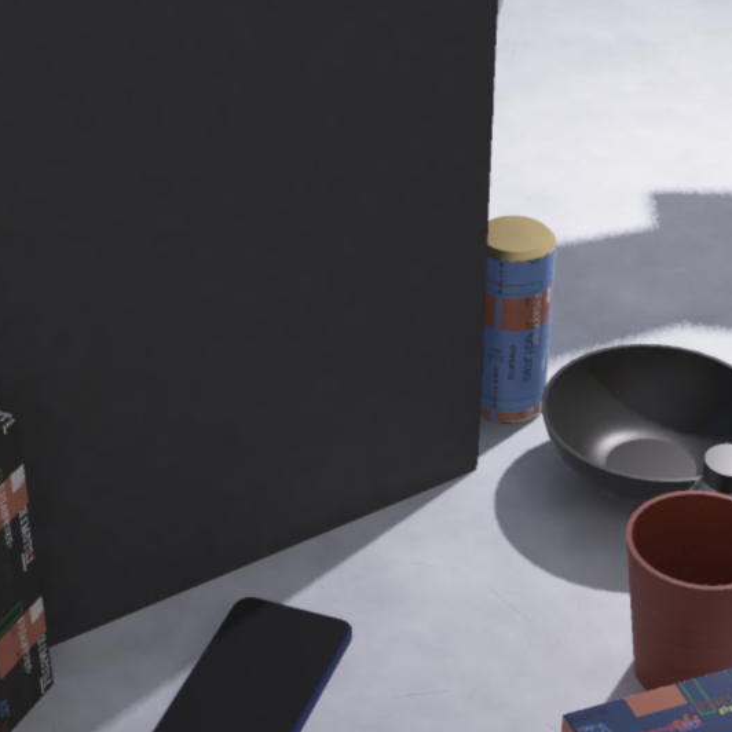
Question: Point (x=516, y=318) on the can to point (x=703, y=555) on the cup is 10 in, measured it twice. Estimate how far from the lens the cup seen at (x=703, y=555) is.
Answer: The depth is 49.1 in.

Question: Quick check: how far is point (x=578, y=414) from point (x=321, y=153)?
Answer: I get 13.8 in.

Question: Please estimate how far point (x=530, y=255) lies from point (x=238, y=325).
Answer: Straight line: 10.2 in.

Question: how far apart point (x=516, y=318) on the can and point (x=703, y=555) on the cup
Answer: It's 10 in.

